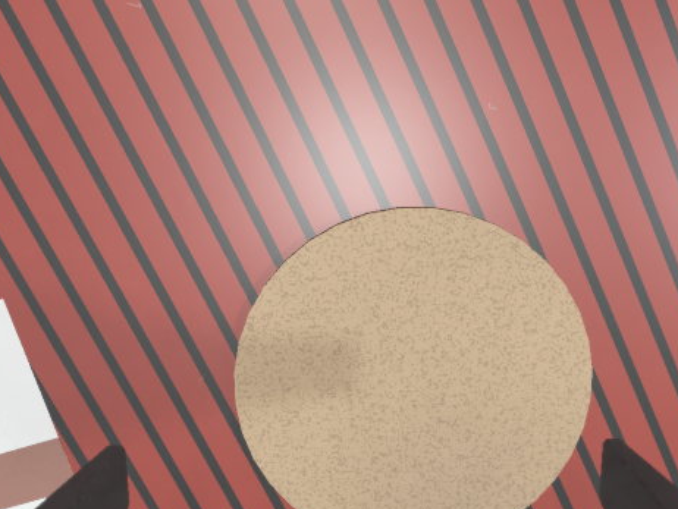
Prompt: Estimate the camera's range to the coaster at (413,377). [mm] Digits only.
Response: 228

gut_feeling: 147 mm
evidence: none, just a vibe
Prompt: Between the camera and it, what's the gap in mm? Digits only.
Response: 228

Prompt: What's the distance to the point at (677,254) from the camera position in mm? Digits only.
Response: 224

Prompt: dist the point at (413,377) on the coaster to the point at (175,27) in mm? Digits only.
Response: 117

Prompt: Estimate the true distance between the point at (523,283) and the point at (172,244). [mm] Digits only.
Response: 100

